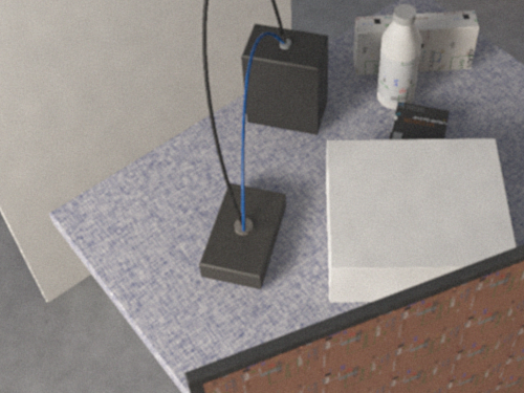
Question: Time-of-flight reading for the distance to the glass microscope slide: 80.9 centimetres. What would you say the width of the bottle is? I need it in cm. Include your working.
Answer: Depth ≈ 119.5 cm
Edge pixels: (381, 54), (418, 59)
Span in pixels = √((418 - 381)² + (59 - 54)²) = 37 px
Focal length ≈ 850 px
Actual span = depth · span in pixels / focal length = 119.5 · 37 / 850 = 5.2 cm
